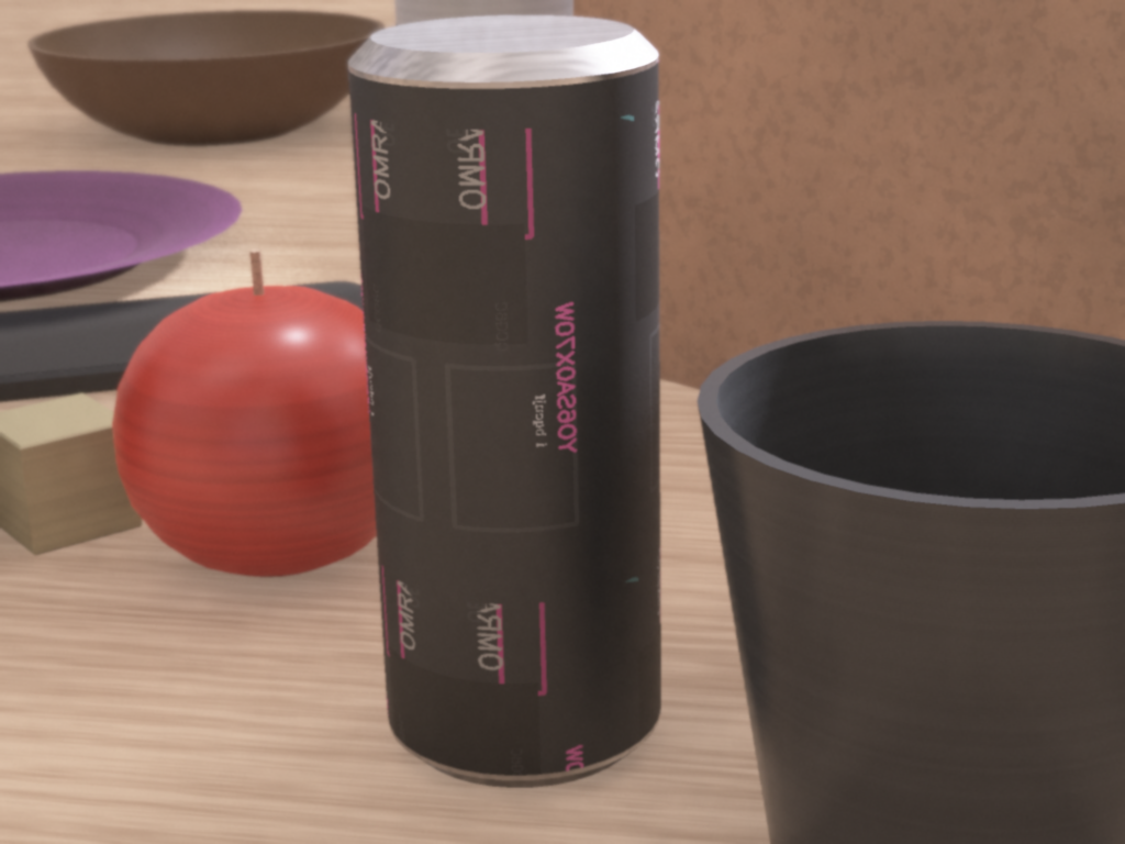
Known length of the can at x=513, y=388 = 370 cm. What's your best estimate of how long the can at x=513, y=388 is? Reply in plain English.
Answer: About 13.8 cm, going by the photo. Is 370 cm a typo?
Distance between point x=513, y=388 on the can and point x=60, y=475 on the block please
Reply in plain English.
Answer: roughly 17.5 cm
